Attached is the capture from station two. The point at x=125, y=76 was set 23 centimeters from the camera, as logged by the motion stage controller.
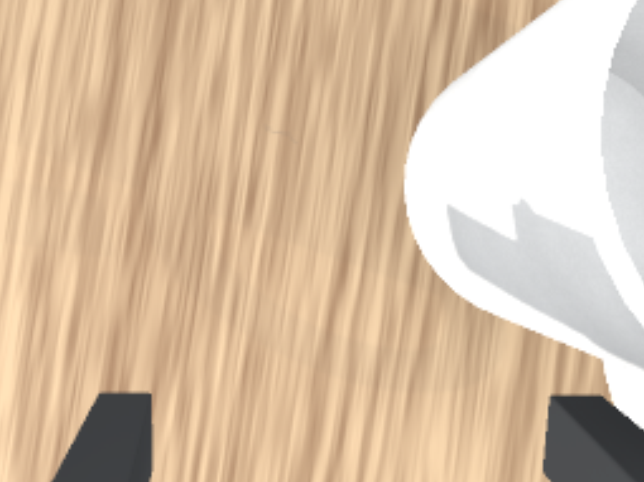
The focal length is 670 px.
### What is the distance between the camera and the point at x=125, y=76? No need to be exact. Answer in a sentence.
In camera coordinates, the point at x=125, y=76 has a depth of 23 centimeters.

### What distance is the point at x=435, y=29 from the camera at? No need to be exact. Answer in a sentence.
The camera sees the point at x=435, y=29 at a depth of 24 centimeters.

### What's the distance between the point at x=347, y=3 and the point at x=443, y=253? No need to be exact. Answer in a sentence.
From the point at x=347, y=3 to the point at x=443, y=253 it is 9 centimeters.

